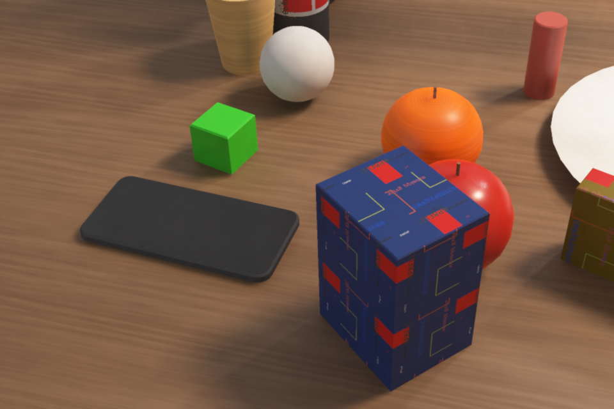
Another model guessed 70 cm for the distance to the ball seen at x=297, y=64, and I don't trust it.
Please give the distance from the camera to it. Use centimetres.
74.1 cm
